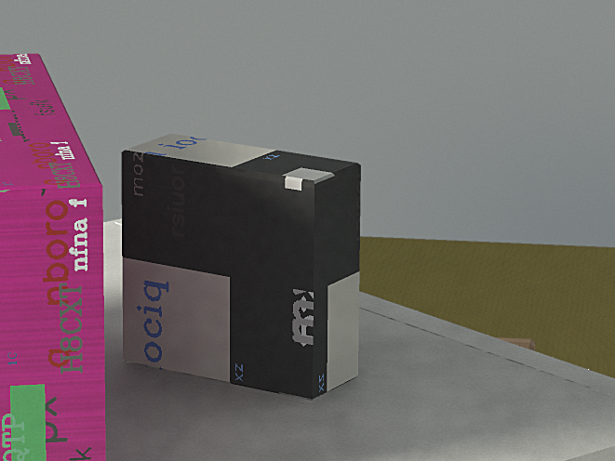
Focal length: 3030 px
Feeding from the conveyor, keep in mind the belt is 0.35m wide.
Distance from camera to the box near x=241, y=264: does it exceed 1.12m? no
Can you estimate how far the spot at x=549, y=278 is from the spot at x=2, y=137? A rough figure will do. 4.64m
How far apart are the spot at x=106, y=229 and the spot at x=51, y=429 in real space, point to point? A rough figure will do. 0.3m
